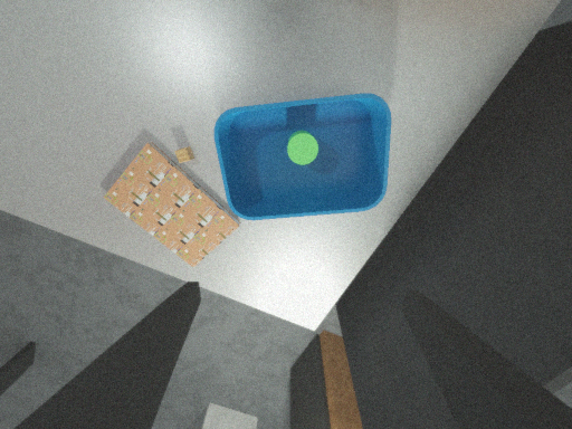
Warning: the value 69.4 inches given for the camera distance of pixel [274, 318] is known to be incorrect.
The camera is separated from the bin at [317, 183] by 18 inches.
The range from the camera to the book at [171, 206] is 18.5 inches.
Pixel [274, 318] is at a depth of 60.5 inches.
